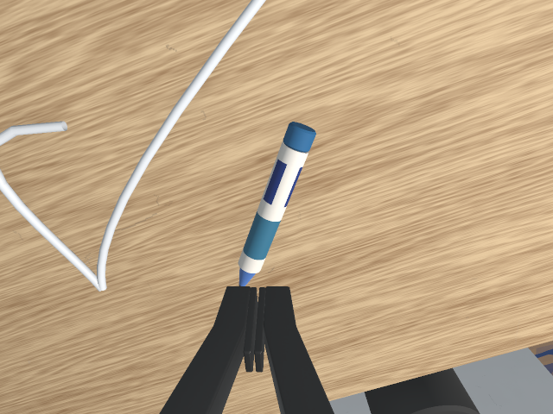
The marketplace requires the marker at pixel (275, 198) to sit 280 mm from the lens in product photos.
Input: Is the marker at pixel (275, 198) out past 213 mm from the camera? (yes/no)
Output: No.
